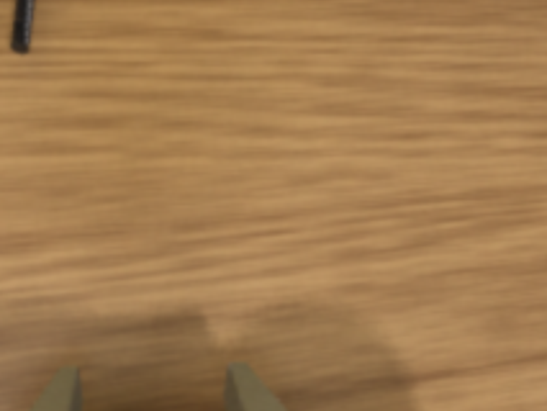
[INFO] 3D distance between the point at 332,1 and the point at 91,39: 9 cm.
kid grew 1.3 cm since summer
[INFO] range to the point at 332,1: 21 cm.
